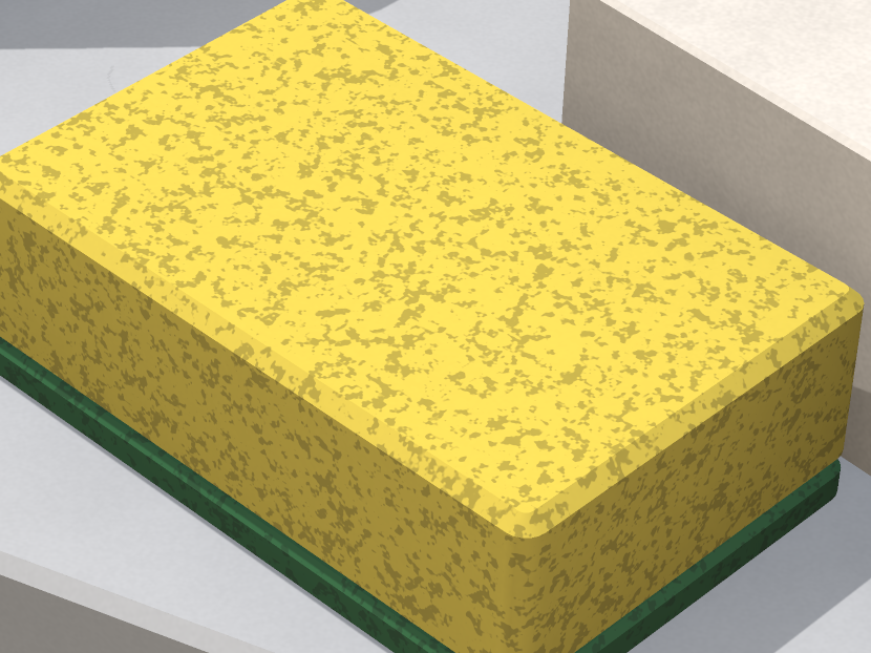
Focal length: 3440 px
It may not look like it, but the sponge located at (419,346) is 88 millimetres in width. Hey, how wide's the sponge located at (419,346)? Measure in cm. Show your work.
Real span = 8.8 cm, as given
No estimate is needed, so the answer is 8.8 cm.
